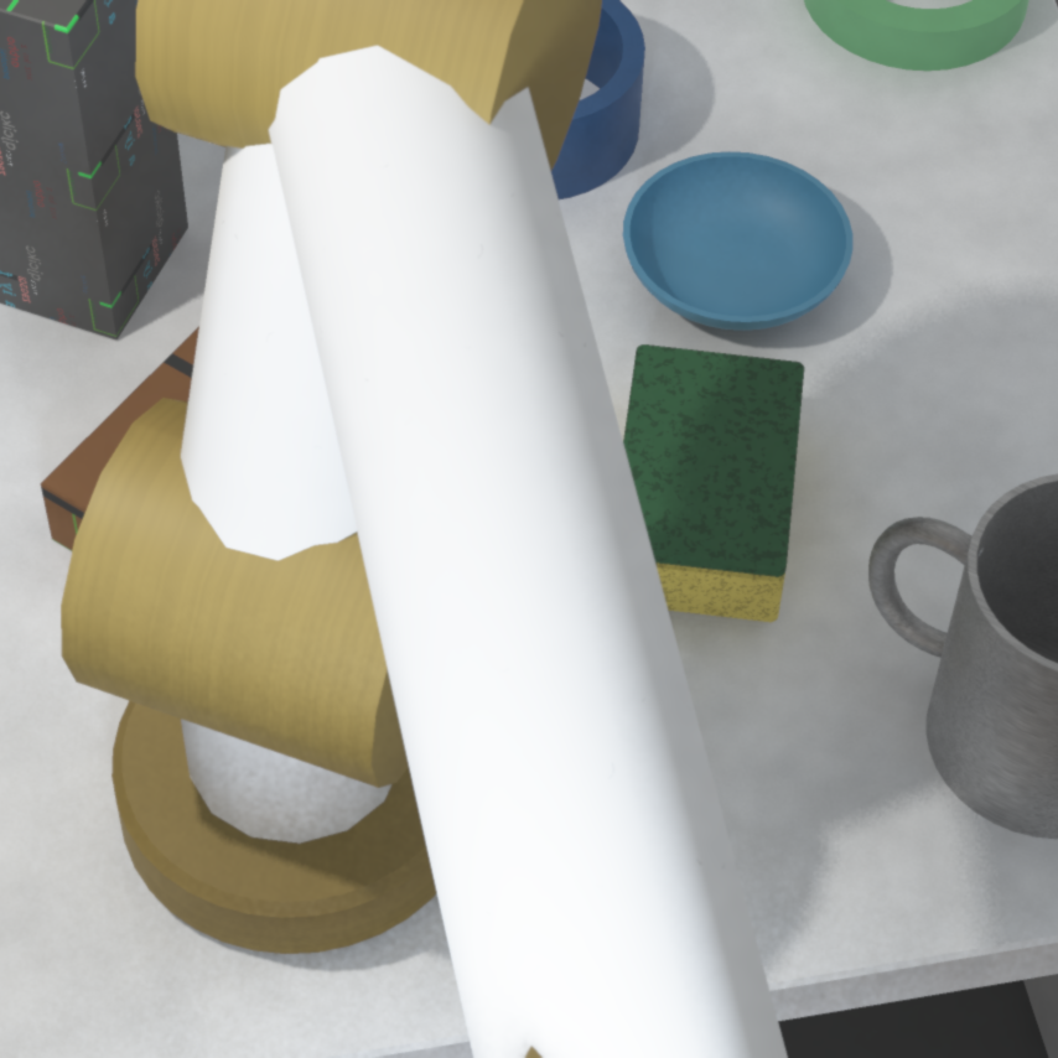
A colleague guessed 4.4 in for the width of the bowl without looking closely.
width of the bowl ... 3.8 in
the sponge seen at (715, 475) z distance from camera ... 41 in
